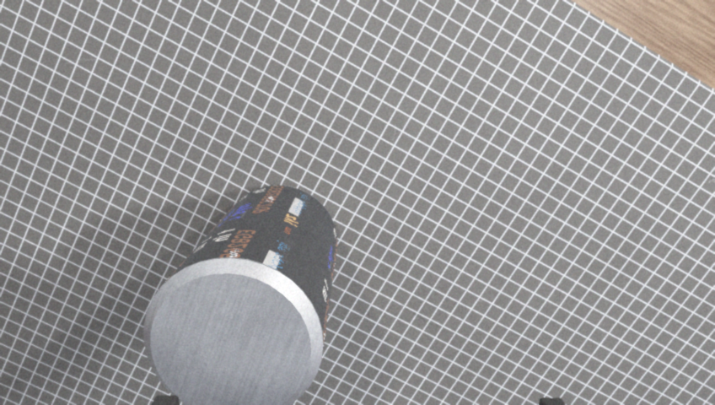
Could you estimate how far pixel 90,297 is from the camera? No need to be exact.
Roughly 32 cm.
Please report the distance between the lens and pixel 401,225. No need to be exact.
The depth is 31 cm.
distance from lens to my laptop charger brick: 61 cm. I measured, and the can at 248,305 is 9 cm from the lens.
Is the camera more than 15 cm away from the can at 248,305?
No.
